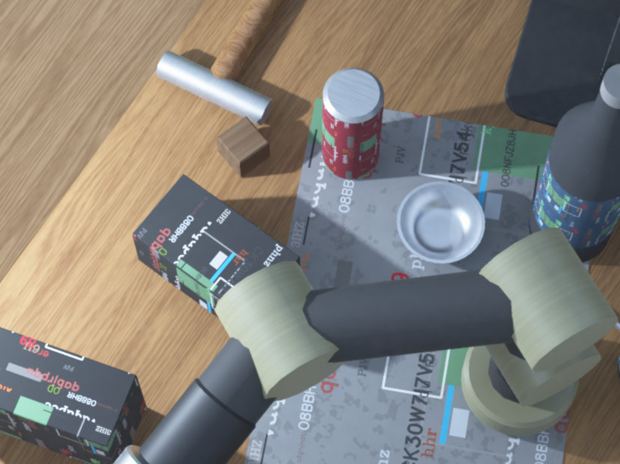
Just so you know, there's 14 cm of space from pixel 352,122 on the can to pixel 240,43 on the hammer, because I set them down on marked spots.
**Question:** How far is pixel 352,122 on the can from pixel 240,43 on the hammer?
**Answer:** 14 cm

